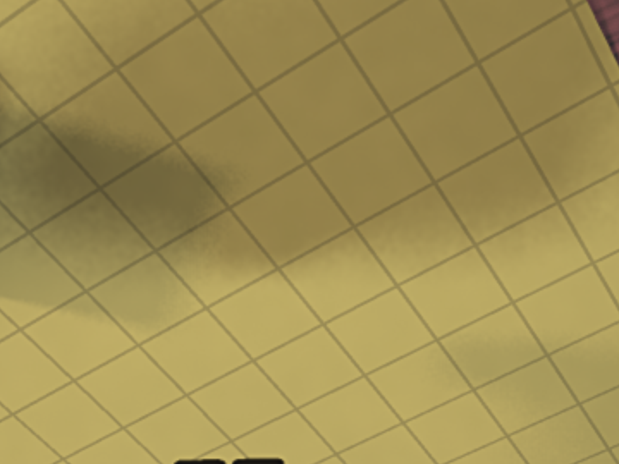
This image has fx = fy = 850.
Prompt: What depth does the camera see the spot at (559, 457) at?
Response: about 21.1 centimetres

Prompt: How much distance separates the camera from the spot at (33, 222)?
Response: about 16 centimetres

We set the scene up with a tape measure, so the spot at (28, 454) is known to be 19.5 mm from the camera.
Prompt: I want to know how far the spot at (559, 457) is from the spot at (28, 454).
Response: about 12.4 centimetres

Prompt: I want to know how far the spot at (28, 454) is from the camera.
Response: About 19.5 centimetres, going by the photo. Is 19.5 mm a typo?

